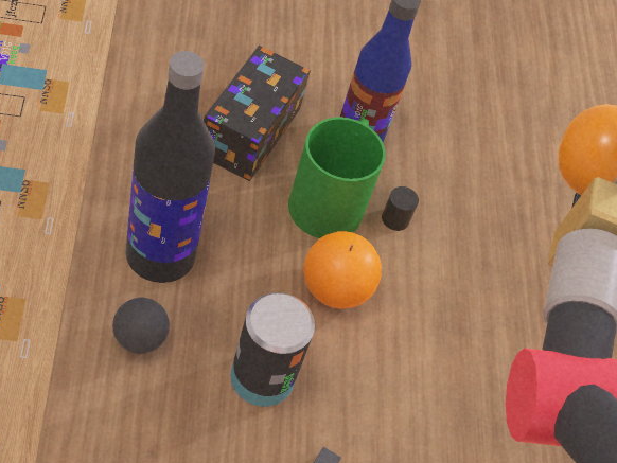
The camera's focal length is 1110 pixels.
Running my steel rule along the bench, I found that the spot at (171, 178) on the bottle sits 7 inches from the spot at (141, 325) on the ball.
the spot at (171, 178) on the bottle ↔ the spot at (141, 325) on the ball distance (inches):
7
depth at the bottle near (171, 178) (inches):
46
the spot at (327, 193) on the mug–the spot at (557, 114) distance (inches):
18
